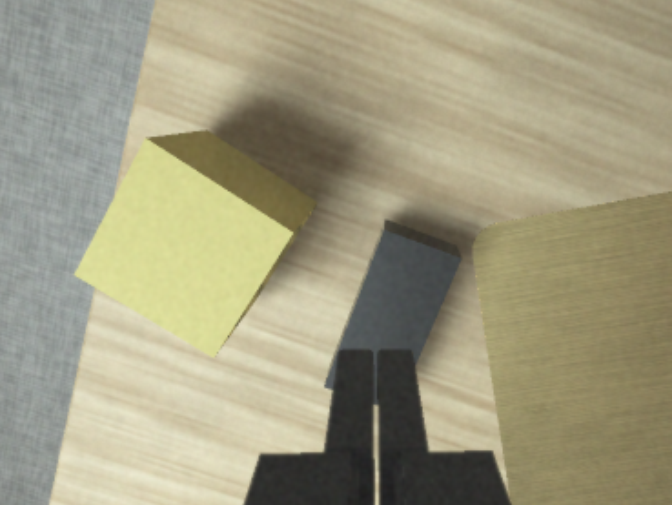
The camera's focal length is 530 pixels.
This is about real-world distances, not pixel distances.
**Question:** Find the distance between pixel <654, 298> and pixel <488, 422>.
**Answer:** about 9.1 cm

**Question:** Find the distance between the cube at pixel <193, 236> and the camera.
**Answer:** about 17.3 cm

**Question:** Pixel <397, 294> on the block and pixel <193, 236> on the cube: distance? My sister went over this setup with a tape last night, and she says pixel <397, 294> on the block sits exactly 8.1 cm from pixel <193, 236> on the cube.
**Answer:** 8.1 cm

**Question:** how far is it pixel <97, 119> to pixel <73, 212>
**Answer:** about 17.5 cm

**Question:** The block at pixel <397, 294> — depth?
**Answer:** about 20.7 cm

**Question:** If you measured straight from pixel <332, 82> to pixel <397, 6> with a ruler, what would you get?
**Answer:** about 3.8 cm

